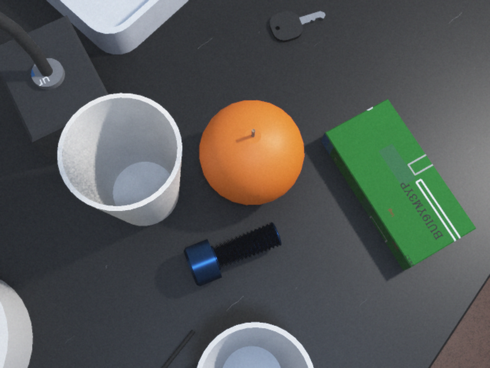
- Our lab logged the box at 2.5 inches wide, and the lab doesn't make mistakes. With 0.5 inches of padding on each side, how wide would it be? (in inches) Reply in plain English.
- Going by the figure you gave, it's 3.5 inches.
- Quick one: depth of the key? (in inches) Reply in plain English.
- The depth is 19.7 inches.
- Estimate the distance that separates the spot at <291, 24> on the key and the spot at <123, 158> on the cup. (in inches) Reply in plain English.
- 7.4 inches
